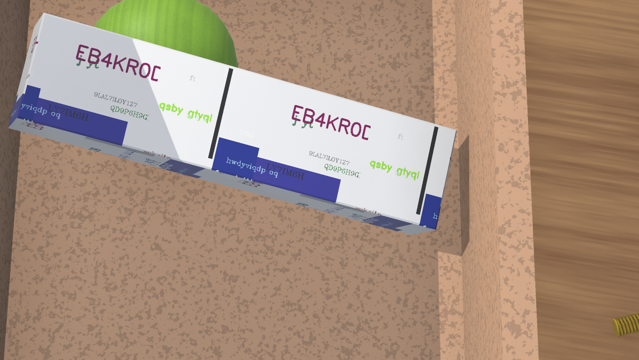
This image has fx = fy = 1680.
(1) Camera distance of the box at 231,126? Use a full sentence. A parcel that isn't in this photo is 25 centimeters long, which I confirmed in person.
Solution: Measured from the camera, the box at 231,126 is 76.8 centimeters away.
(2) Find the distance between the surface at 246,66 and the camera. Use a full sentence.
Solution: The surface at 246,66 sits 90.8 centimeters from the camera.
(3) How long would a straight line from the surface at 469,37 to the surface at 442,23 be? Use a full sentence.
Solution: Measured in 3D, the distance from the surface at 469,37 to the surface at 442,23 is 11.7 centimeters.
